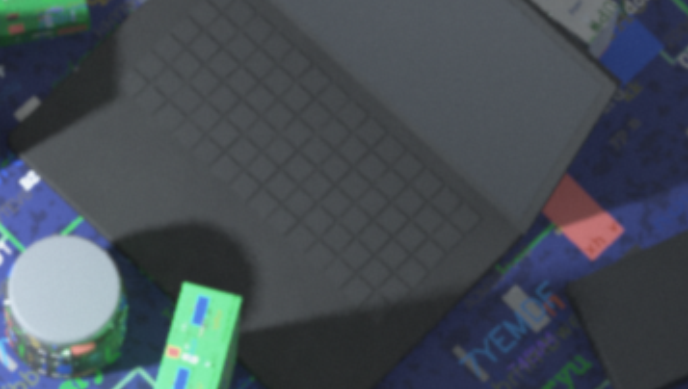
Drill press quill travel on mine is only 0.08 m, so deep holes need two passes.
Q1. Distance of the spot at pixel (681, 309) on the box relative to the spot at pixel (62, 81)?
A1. Approximately 0.48 m.

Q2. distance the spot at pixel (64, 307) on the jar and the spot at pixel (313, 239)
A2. Around 0.21 m, point to point.

